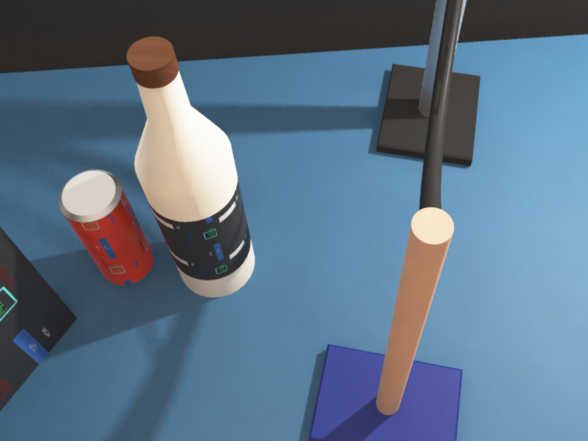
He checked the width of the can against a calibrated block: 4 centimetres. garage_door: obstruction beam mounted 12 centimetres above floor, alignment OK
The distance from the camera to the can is 44.9 centimetres.
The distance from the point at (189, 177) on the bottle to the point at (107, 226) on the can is 9.5 centimetres.
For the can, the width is 4 centimetres.
